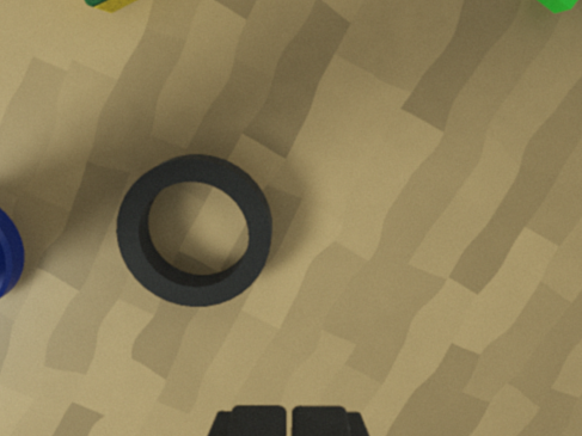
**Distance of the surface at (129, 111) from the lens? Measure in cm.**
about 36.2 cm

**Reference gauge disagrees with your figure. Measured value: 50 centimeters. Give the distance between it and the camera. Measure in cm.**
50 cm

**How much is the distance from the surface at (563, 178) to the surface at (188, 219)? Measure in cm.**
about 37.4 cm

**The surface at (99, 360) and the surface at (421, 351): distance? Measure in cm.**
about 35 cm

